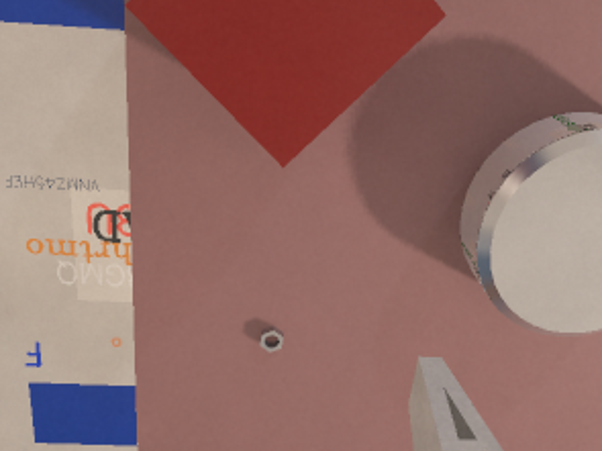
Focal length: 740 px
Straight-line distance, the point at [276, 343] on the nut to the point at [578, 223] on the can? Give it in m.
0.135 metres
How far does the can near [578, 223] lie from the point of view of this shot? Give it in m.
0.279 metres
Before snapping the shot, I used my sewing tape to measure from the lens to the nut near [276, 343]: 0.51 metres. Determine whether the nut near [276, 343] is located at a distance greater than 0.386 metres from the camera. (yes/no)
yes
